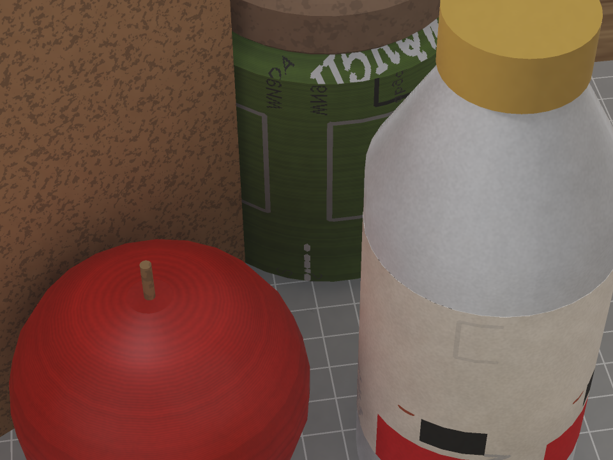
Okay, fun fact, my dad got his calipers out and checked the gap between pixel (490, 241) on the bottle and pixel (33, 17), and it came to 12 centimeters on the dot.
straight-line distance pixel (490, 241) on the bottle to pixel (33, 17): 12 centimeters
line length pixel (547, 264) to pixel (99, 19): 12.6 centimeters
